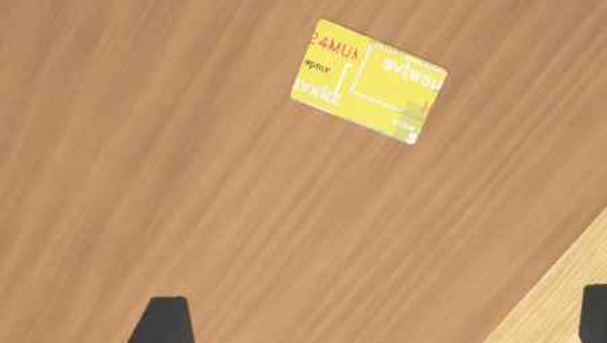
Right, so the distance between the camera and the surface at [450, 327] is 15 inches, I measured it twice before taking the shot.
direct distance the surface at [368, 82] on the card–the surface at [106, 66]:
5 inches
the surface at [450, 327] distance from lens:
15 inches
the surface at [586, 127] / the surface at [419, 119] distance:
4 inches
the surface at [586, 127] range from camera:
13 inches
